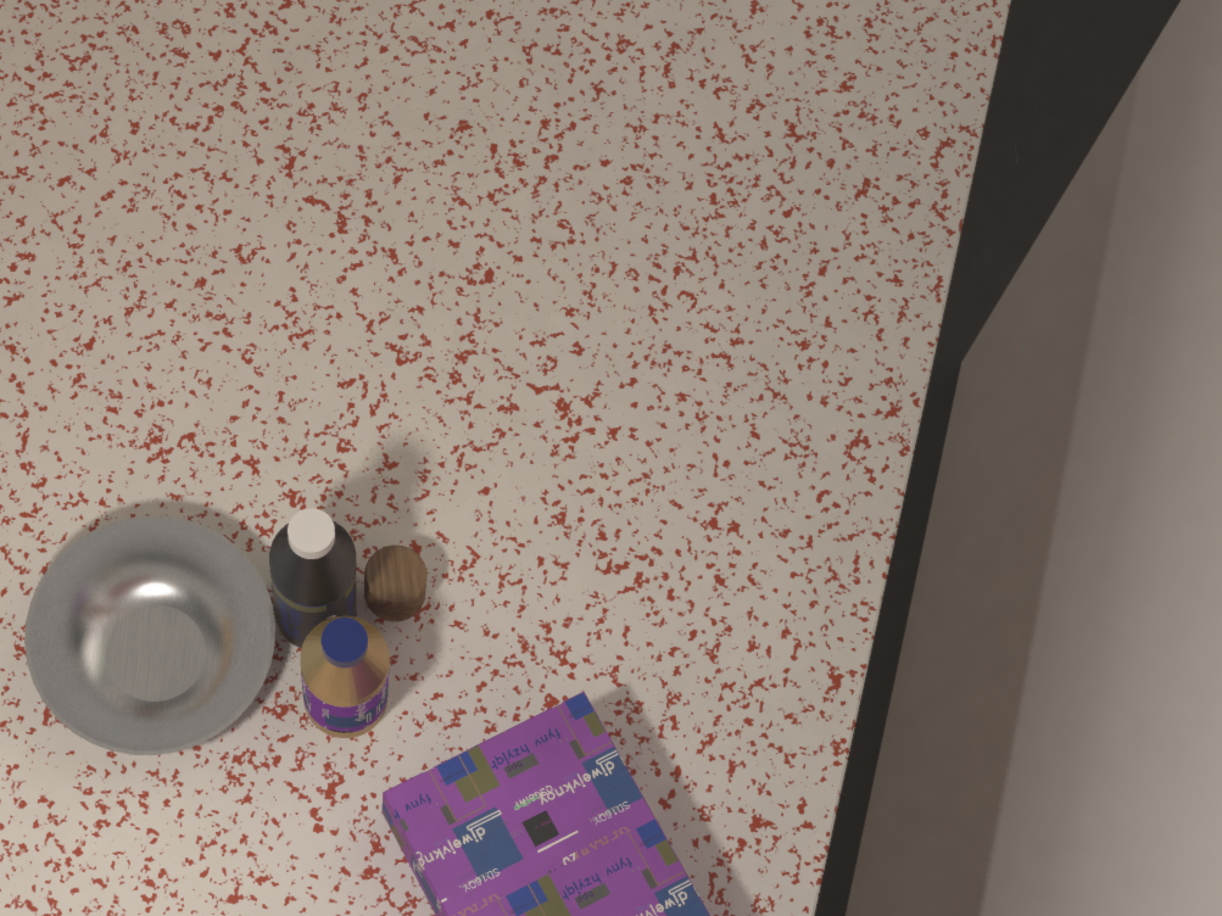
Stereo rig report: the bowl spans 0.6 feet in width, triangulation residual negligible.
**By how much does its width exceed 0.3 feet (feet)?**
Going by the figure you gave, it's 0.3 feet.

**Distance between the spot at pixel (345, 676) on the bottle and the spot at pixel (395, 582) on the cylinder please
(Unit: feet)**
I get 0.4 feet.

